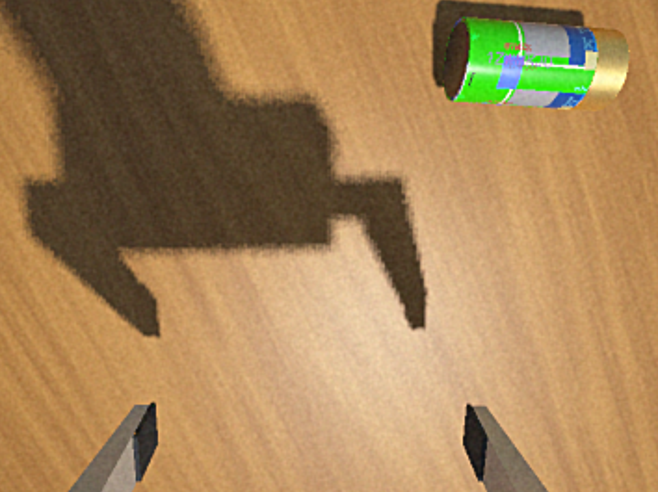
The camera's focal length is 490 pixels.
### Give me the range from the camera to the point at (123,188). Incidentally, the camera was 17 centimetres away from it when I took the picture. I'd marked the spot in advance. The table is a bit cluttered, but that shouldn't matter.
17 centimetres

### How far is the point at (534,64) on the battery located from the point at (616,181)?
approximately 6.6 centimetres

